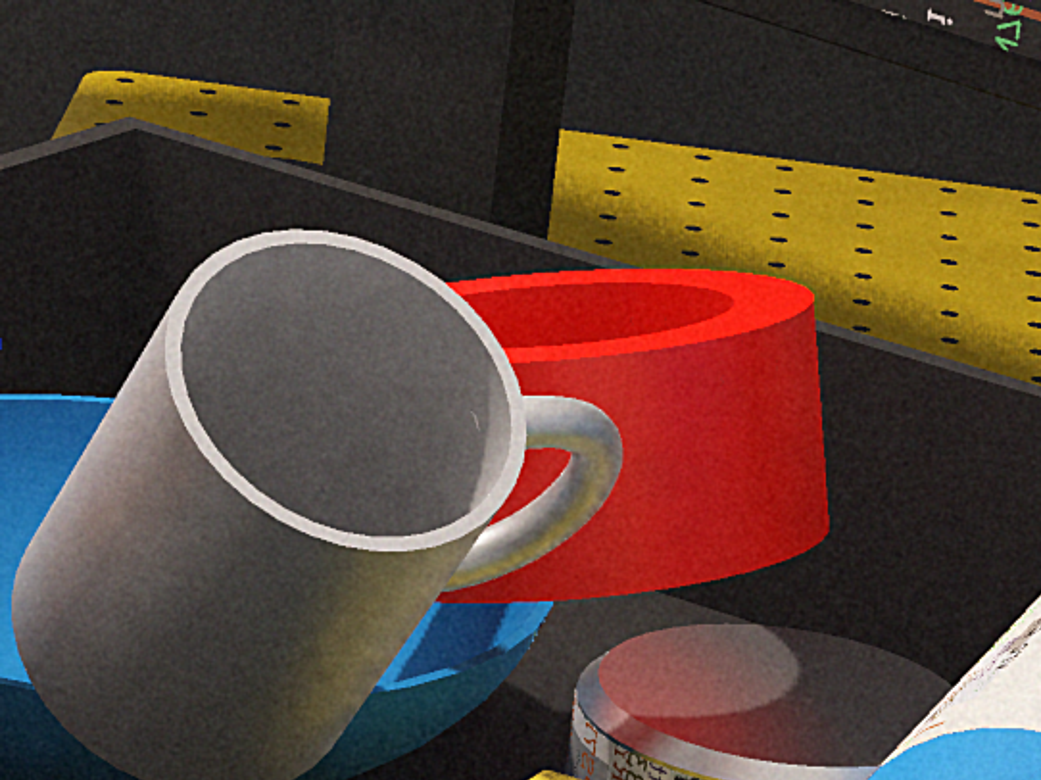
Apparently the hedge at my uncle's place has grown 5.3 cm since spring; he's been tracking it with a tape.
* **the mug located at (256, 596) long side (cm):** 11.2
